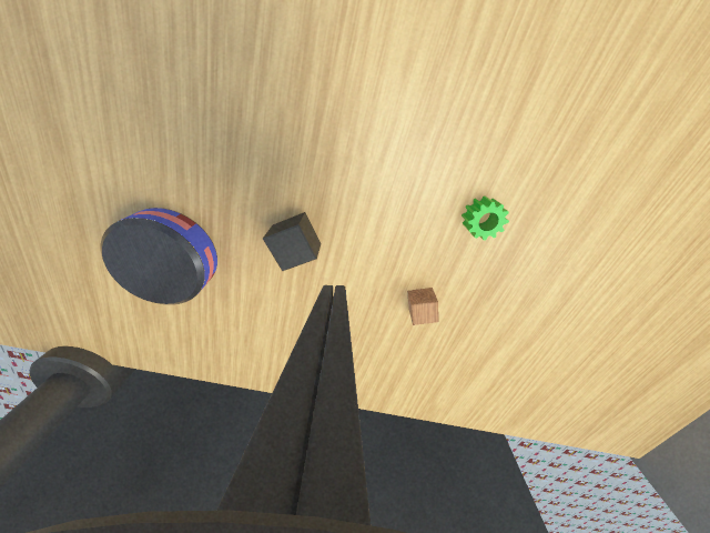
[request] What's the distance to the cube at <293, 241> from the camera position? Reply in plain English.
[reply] Estimated at 22.8 centimeters.
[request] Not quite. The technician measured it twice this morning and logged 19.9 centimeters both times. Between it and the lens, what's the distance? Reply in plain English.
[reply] I'll go with the given 19.9 centimeters.
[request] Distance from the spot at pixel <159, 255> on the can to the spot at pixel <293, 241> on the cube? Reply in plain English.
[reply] I get 9.9 centimeters.
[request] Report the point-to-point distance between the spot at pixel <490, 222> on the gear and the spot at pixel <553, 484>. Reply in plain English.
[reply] It comes to 228.2 centimeters.
